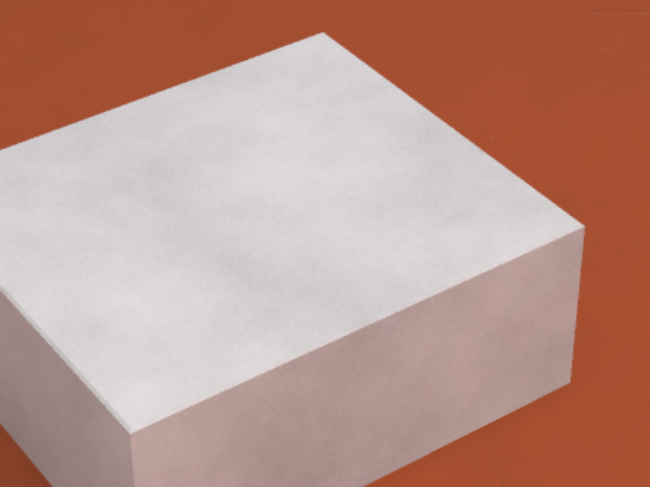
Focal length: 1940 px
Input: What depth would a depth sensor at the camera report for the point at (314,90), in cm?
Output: 54.4cm.
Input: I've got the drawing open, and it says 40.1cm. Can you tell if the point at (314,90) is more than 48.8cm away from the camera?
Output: No.
